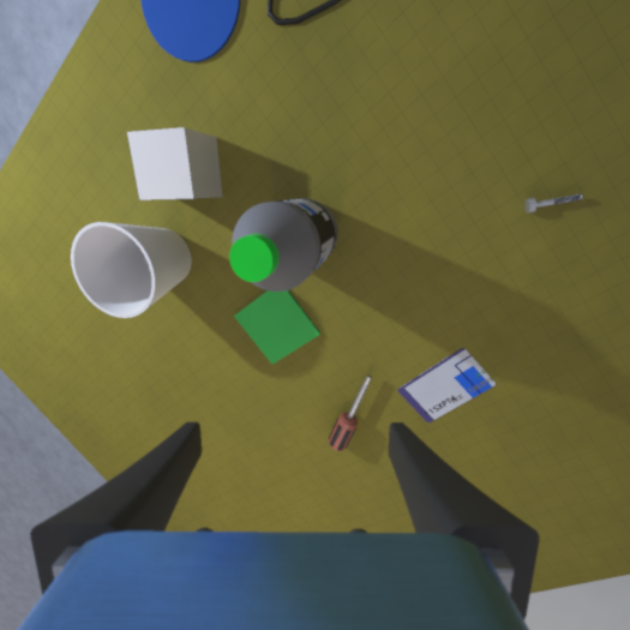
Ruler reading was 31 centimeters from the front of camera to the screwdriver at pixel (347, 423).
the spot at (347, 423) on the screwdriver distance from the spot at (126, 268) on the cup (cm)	24.2
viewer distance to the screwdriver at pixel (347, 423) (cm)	31
